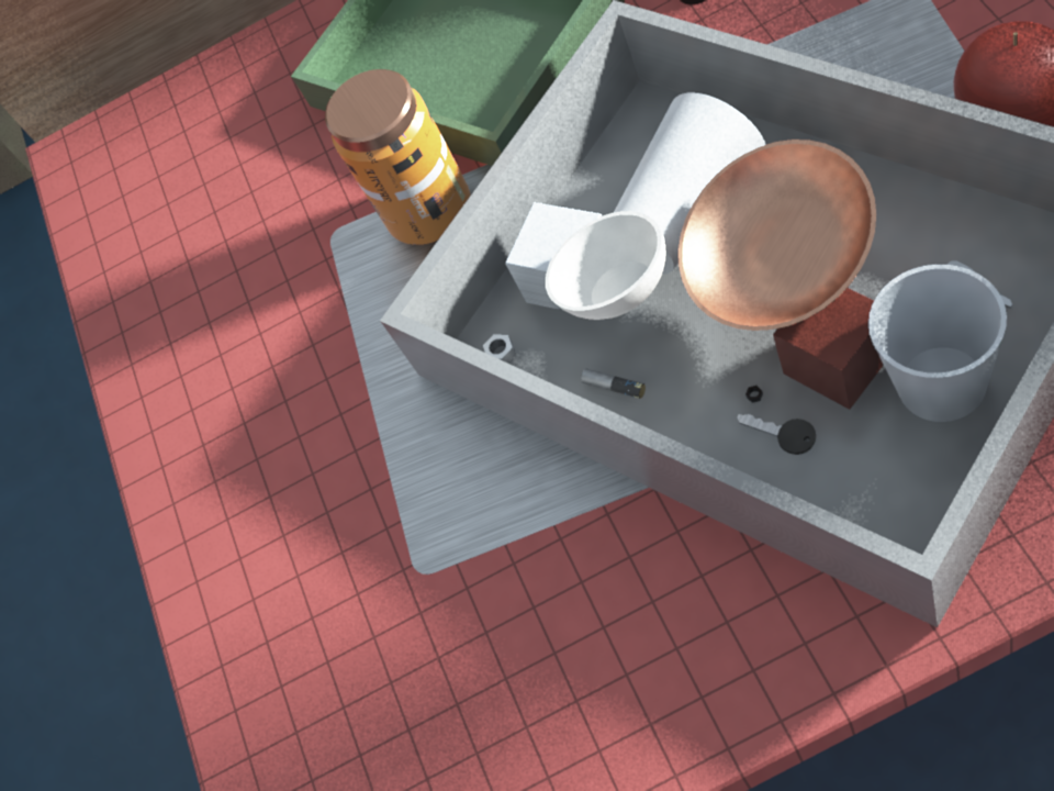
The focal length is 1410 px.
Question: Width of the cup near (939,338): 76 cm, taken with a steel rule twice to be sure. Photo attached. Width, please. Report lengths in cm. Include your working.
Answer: 76 cm can't be right, so I'll go by the picture.
Distance from the camera: about 82.1 cm
Opposite edges: (870, 320), (995, 359)
Size in pixels = sqrt((995 - 870)^2 + (359 - 320)^2) = 131 px
Physical size = distance from the camera * size in pixels / focal length = 82.1 * 131 / 1410 = 7.6 cm
